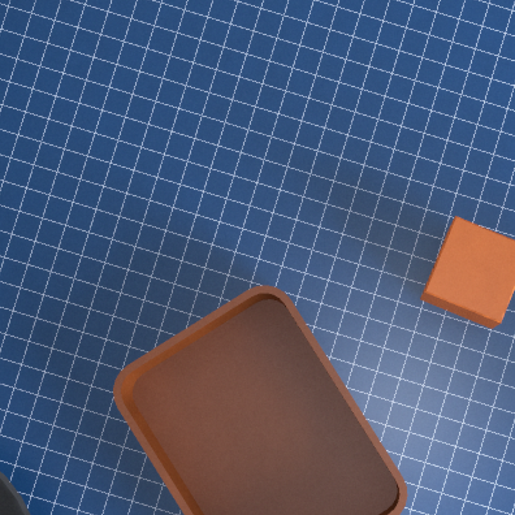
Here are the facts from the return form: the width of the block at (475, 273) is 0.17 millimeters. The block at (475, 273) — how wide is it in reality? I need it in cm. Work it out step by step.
0.17 millimeters can't be right, so I'll go by the picture.
Depth: about 70.9 cm
Endpoints: (437, 257), (514, 288)
Apparent size = sqrt((514 - 437)^2 + (288 - 257)^2) = 83 px
Focal length: about 1260 px
Real size = depth * apparent size / focal length = 70.9 * 83 / 1260 = 4.7 cm
